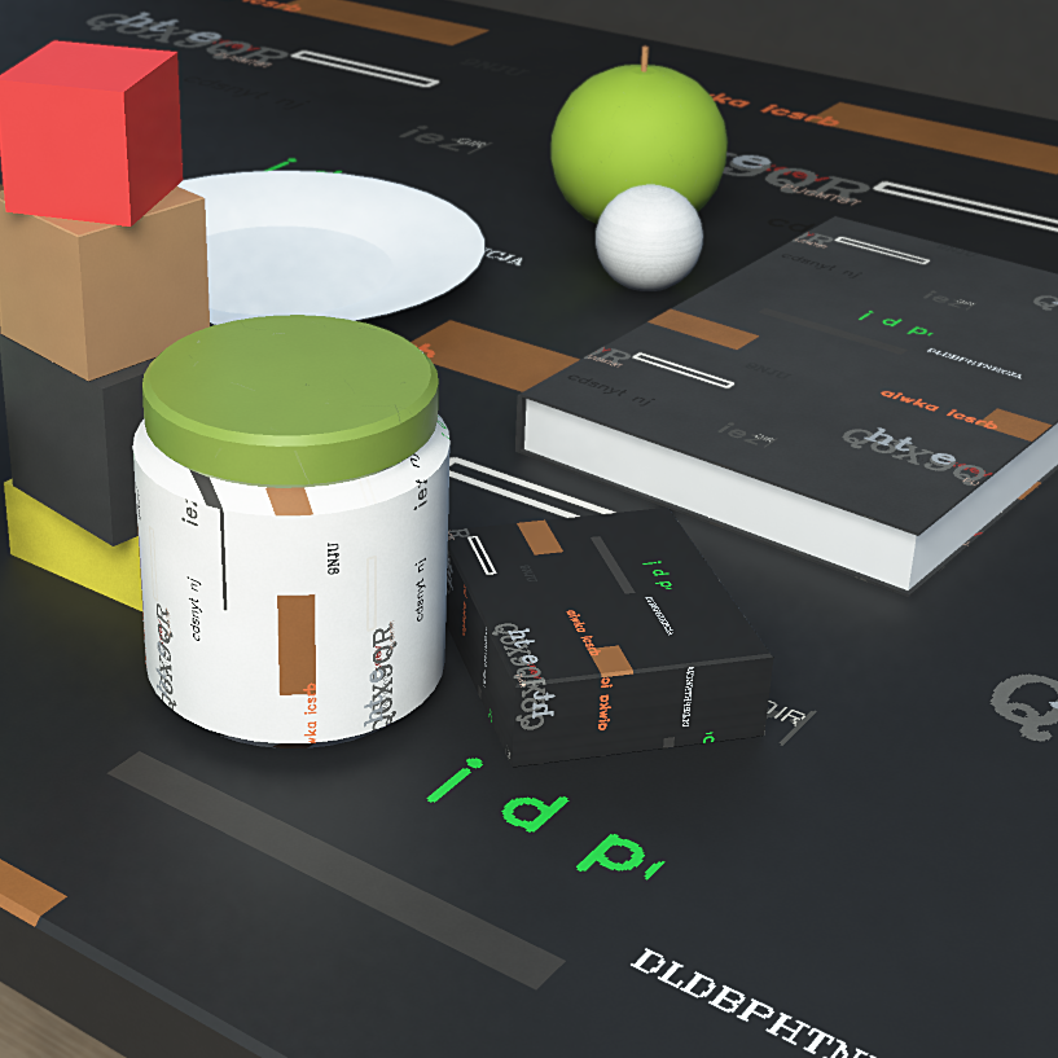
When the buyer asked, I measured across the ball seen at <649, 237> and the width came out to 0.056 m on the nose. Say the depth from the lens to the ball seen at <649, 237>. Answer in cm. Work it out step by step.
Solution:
Real size = 5.6 cm, as given
Edges: (596, 238), (702, 238)
Apparent size = 702 - 596 = 106 px
Focal length ≈ 2050 px
Depth = focal length * real size / apparent size = 2050 * 5.6 / 106 = 108.3 cm
